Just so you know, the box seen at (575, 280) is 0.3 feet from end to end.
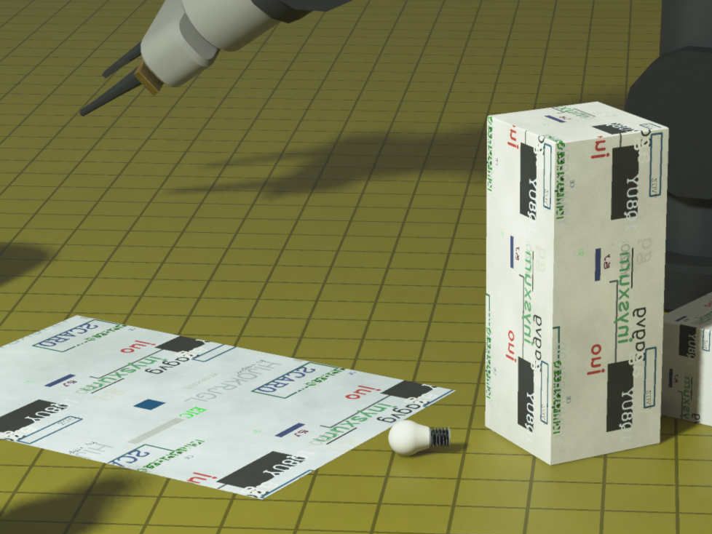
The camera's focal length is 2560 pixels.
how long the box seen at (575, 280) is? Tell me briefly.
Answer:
0.3 feet end to end.
